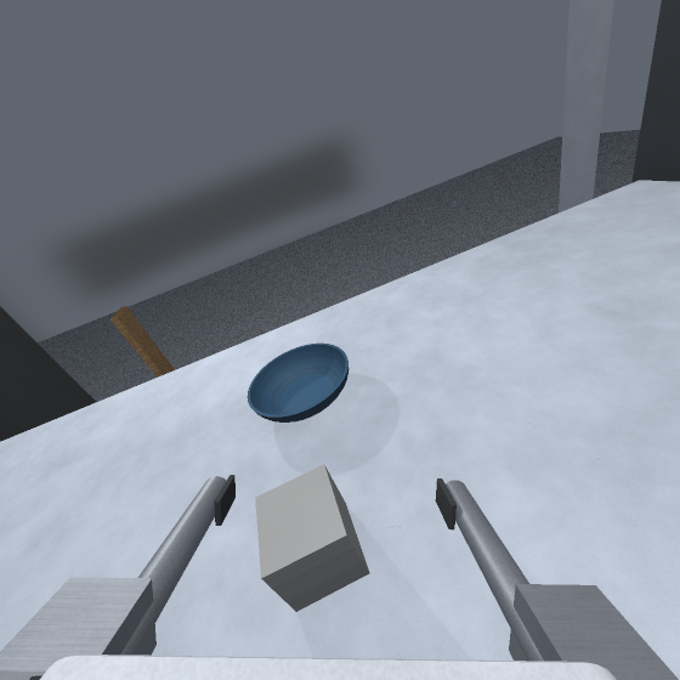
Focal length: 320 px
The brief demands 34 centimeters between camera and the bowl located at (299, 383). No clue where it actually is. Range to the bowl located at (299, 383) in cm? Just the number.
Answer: 37.2
